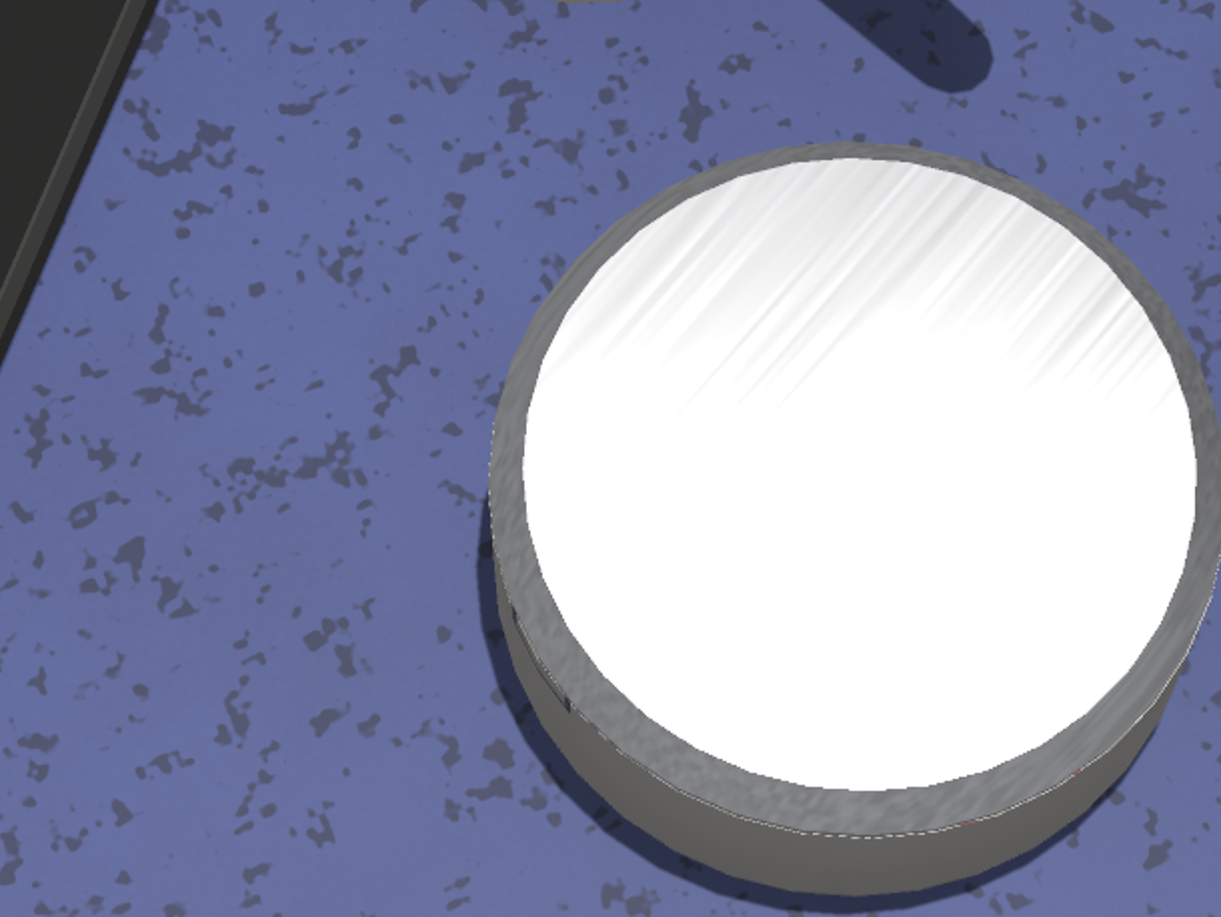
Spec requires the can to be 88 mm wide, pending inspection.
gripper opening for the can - 84 mm
